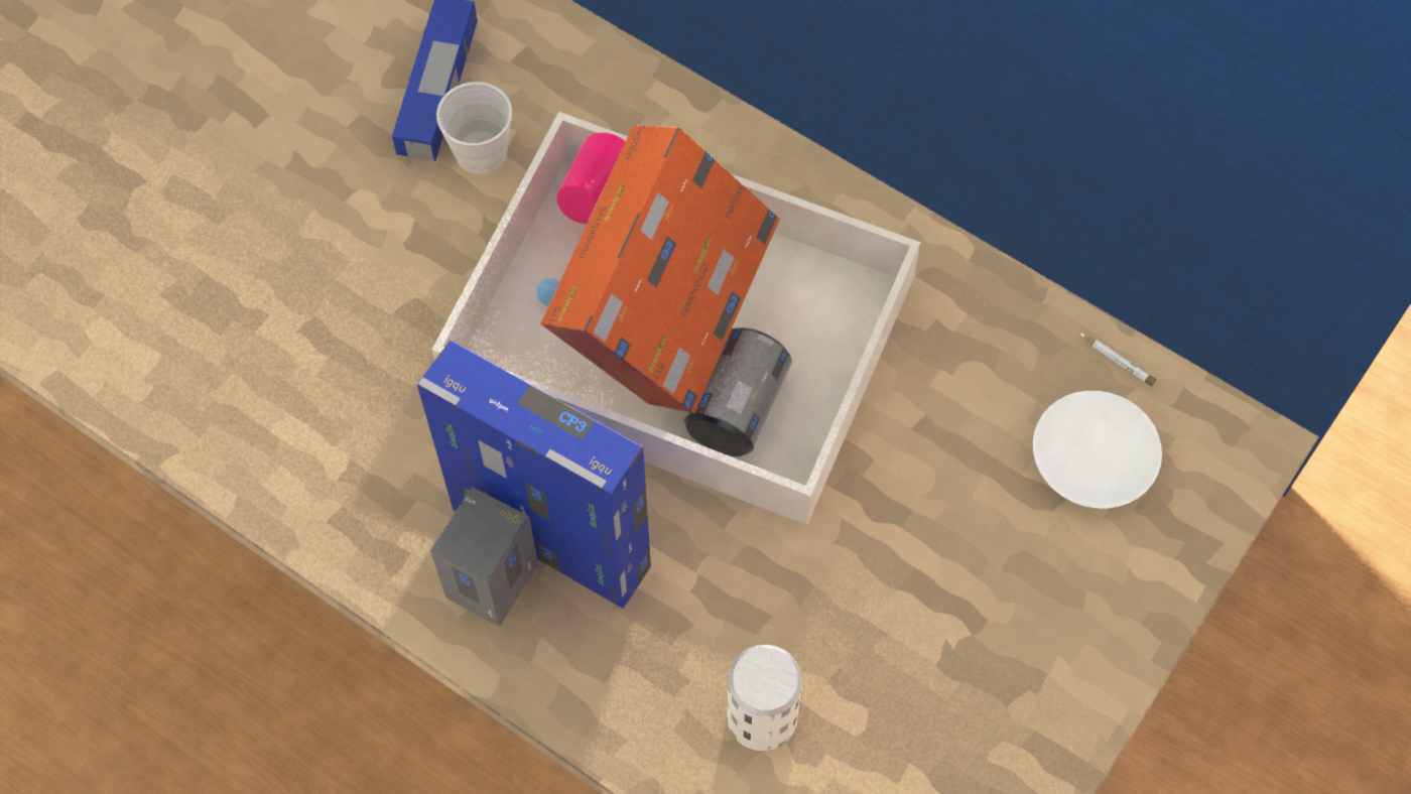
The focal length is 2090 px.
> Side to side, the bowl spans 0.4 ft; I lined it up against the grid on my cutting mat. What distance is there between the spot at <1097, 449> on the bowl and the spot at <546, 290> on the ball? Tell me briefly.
It comes to 1.8 ft.
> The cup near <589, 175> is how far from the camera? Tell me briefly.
6.7 ft from the camera.
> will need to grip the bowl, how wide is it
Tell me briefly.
According to the information above, 0.4 ft.
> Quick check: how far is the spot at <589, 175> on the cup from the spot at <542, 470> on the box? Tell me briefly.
Straight line: 1.3 ft.
